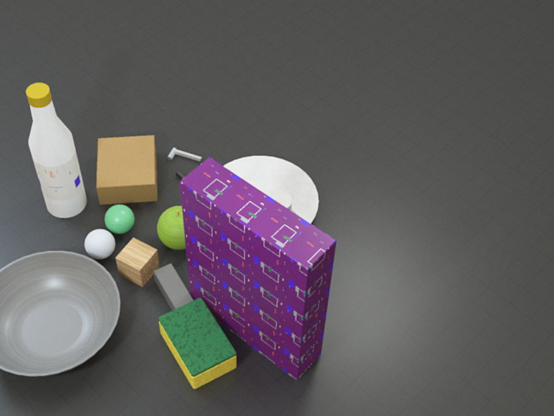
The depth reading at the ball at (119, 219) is 48.6 inches.
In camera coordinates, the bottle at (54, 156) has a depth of 46.3 inches.
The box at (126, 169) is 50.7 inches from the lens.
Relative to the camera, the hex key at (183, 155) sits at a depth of 53.5 inches.
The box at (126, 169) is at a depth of 50.7 inches.
